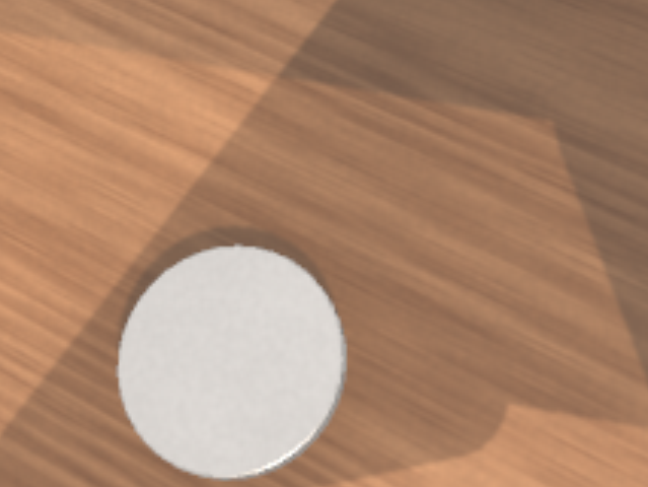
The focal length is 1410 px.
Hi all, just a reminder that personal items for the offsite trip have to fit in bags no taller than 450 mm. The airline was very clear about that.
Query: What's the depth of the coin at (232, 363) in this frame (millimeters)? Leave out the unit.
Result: 118
